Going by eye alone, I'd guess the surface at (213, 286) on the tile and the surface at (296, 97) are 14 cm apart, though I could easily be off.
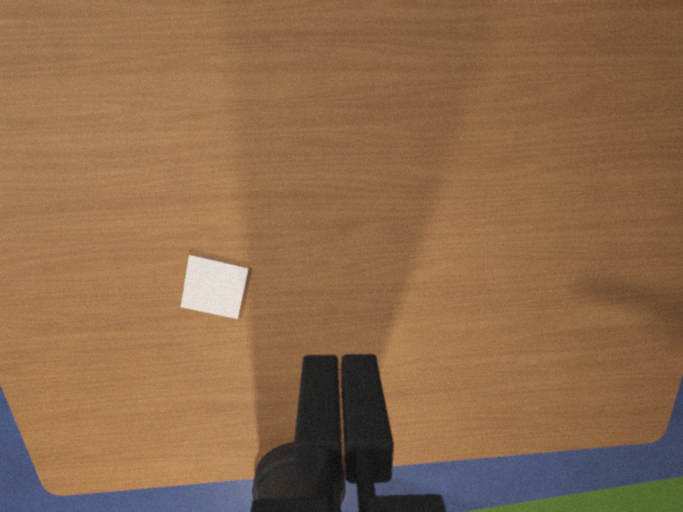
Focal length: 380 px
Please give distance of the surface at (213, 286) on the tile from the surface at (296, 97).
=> About 15.8 cm
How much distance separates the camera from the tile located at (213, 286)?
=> About 30.4 cm
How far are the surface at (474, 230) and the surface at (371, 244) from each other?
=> About 8.4 cm
